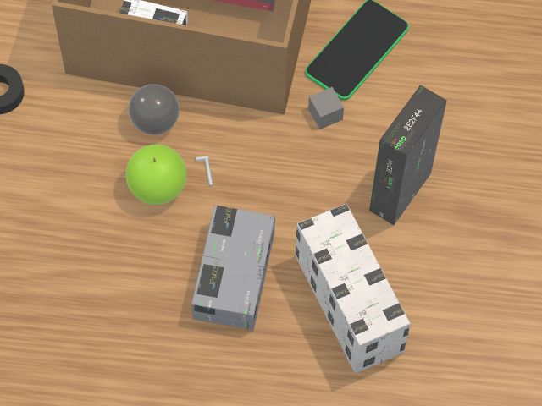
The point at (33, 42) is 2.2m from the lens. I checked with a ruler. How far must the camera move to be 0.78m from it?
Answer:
1.42m
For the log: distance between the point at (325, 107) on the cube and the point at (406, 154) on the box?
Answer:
0.24m
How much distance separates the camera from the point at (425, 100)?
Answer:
1.94m
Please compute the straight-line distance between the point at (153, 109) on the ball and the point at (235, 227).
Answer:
0.19m
